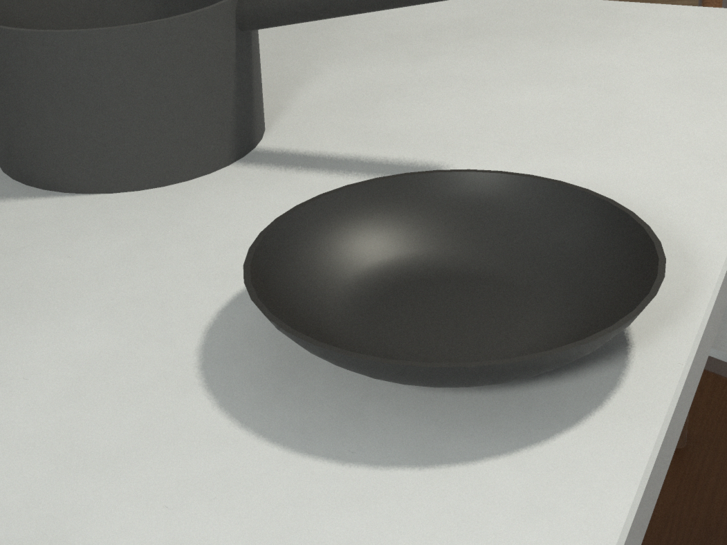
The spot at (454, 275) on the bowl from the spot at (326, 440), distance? About 13.3 centimeters.
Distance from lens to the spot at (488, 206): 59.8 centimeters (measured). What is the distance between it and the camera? 59.8 centimeters.
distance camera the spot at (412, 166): About 70.3 centimeters.
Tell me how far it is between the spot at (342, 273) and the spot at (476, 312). About 6.8 centimeters.
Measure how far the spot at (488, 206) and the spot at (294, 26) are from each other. About 40.5 centimeters.
